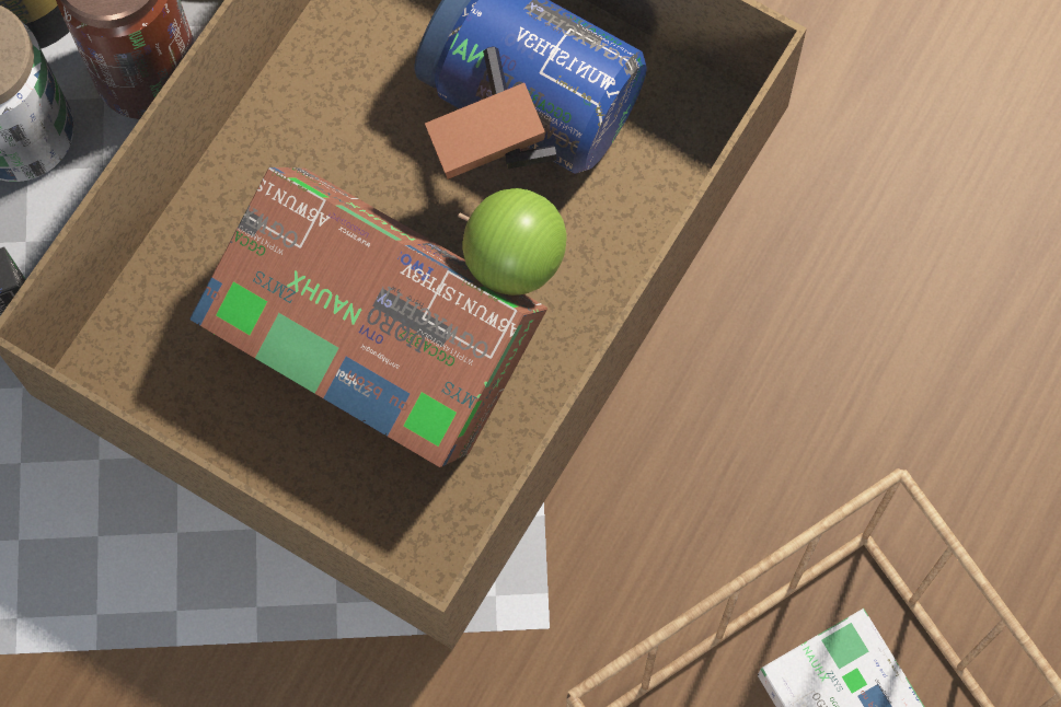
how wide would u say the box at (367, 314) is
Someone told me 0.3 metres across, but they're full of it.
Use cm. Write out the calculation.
Distance from the camera ≈ 141.0 cm
Endpoints: (319, 395), (414, 231)
Apparent size = √((414 − 319)² + (395 − 231)²) = 190 px
Focal length ≈ 2430 px
Physical size = distance from the camera × apparent size ÷ focal length = 141.0 × 190 ÷ 2430 = 11.0 cm
